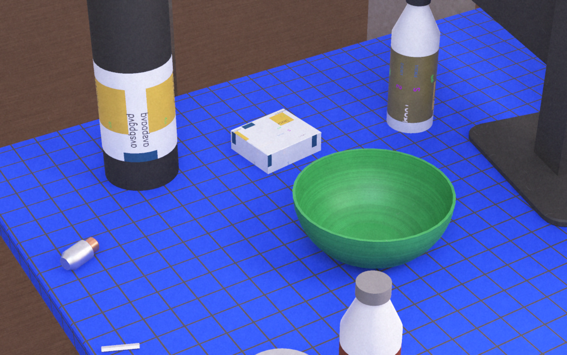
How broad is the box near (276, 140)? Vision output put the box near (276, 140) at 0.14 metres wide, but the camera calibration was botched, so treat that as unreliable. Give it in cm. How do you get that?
Distance: about 137.3 cm
Edge pixels: (241, 155), (311, 126)
Size in pixels = sqrt((311 - 241)^2 + (155 - 126)^2) = 76 px
Focal length: about 1130 px
Physical size = distance * size in pixels / focal length = 137.3 * 76 / 1130 = 9.2 cm
